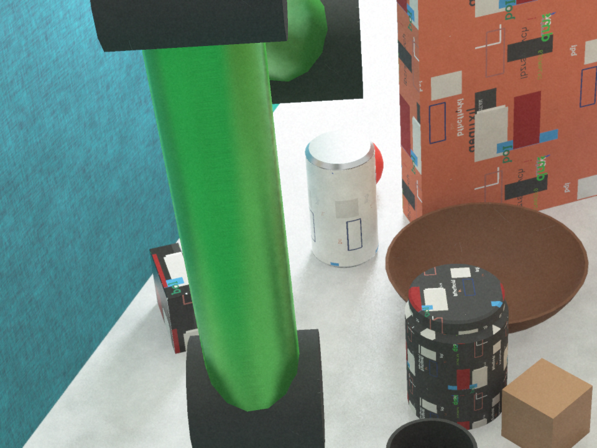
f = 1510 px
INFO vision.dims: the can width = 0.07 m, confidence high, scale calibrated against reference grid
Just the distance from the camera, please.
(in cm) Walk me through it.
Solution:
Physical size ≈ 7.0 cm (given)
Opposite edges: (308, 200), (376, 197)
Size in pixels = √((376 - 308)² + (200 - 197)²) = 68 px
Distance from the camera = focal length × physical size / size in pixels = 1510 × 7.0 / 68 = 155.4 cm
